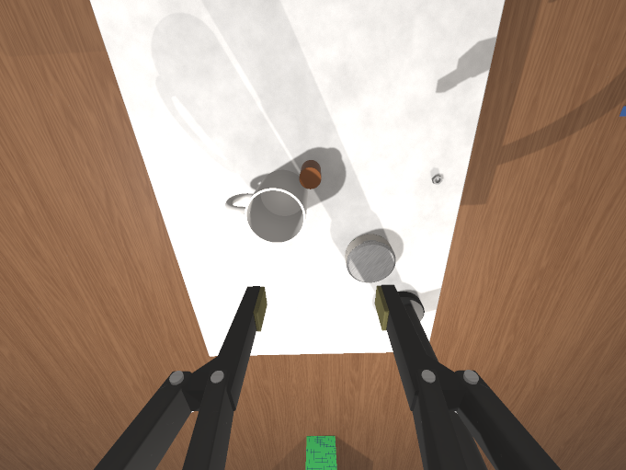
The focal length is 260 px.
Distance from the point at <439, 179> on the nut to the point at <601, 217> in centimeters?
139.7

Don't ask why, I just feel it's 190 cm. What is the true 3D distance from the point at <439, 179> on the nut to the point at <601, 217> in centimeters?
139.7

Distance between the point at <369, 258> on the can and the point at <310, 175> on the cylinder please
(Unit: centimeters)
17.8

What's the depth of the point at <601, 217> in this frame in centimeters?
120.1

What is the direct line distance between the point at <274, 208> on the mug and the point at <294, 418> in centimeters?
214.1

